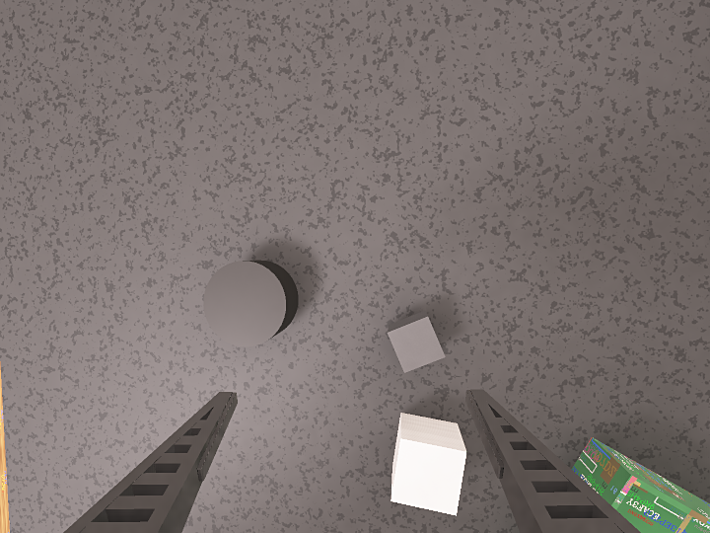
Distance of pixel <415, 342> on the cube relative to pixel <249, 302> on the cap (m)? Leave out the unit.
0.092
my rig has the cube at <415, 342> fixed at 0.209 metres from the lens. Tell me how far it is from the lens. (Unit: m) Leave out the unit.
0.209
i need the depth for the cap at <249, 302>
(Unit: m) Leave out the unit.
0.217
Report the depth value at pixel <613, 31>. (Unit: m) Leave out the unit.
0.215
